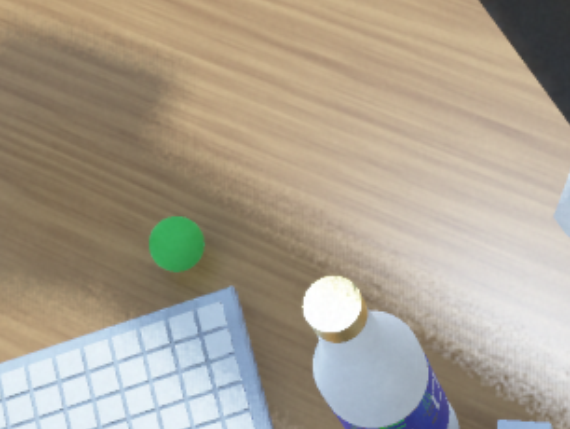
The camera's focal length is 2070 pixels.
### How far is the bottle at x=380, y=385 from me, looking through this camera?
1103 millimeters

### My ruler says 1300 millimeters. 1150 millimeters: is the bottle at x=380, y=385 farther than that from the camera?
yes

